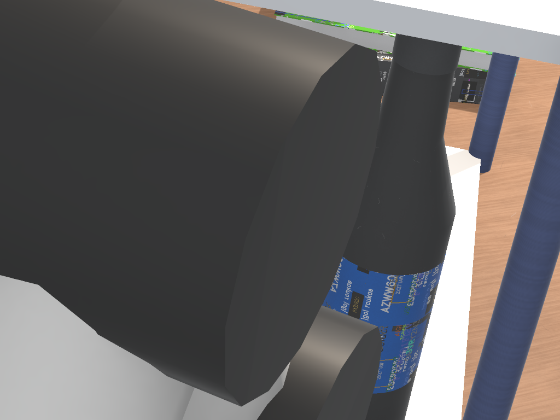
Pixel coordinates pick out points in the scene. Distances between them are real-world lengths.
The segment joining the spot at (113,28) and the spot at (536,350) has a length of 21.1in.
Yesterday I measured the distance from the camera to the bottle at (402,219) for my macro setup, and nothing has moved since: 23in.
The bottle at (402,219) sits 23in from the camera.
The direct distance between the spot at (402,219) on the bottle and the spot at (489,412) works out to 3.9in.
